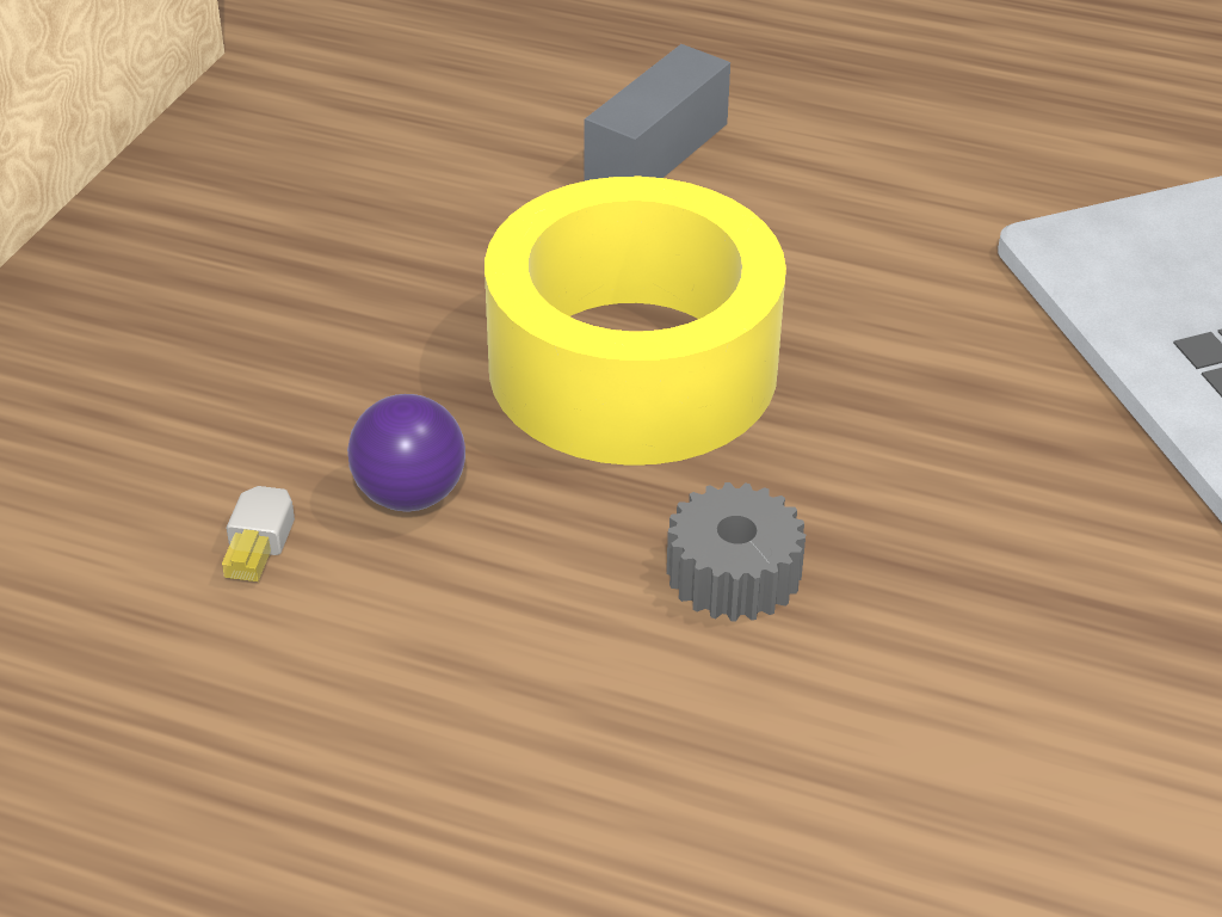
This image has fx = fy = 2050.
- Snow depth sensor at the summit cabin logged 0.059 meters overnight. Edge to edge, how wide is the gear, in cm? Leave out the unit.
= 4.4
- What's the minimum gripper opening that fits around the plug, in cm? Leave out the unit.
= 2
